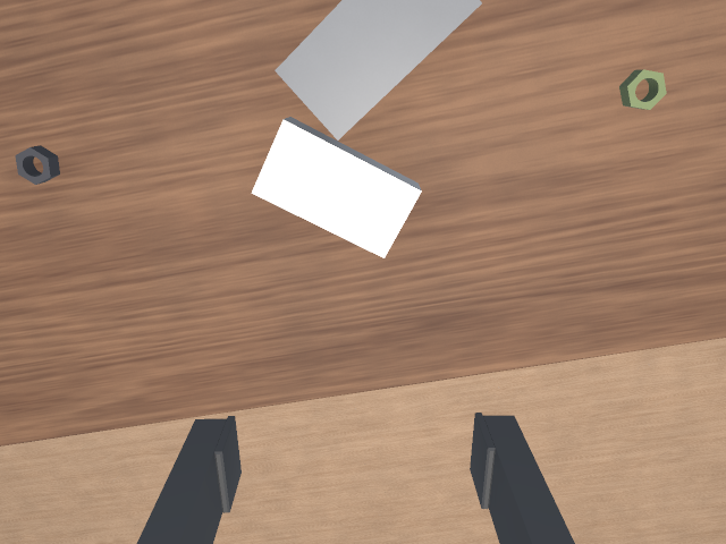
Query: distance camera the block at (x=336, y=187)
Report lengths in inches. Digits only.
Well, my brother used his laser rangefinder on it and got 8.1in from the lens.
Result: 8.1
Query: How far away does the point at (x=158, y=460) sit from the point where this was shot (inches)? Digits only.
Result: 33.4
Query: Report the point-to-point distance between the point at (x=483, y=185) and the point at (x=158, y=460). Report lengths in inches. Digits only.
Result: 32.6
